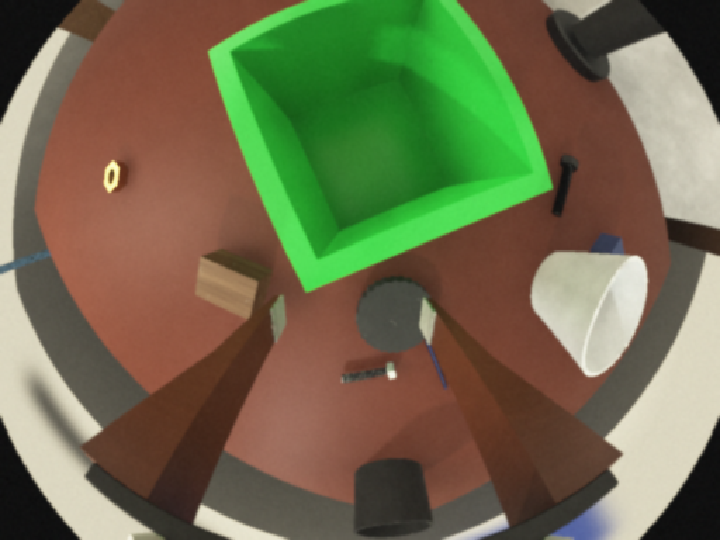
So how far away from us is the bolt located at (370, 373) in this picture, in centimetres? 17.5 centimetres
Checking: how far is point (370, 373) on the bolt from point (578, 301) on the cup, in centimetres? 15.8 centimetres
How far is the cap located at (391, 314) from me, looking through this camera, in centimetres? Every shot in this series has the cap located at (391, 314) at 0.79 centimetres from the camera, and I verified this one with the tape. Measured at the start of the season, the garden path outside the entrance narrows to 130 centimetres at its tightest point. That 0.79 centimetres doesn't fit this picture. I'd estimate 15.8 centimetres.
